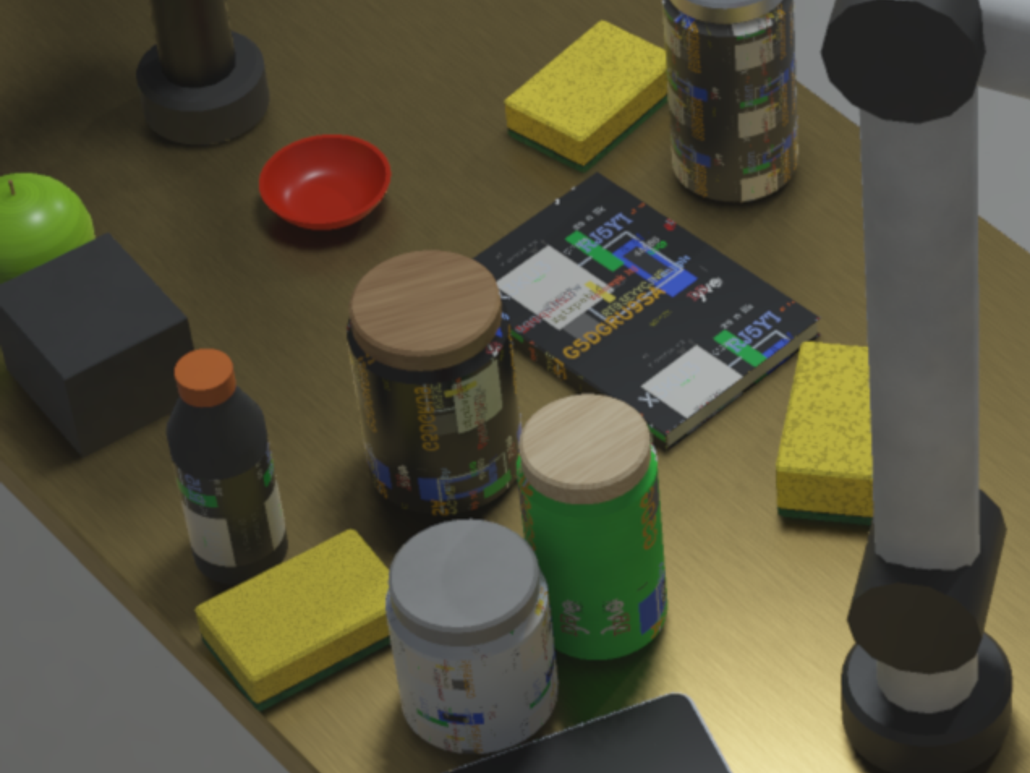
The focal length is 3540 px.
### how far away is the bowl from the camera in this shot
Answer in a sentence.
The depth of the bowl is 2.1 metres.

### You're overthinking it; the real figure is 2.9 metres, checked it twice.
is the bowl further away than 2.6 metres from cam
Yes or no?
yes

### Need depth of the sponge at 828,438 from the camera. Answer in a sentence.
Relative to the camera, the sponge at 828,438 sits at a depth of 2.6 metres.

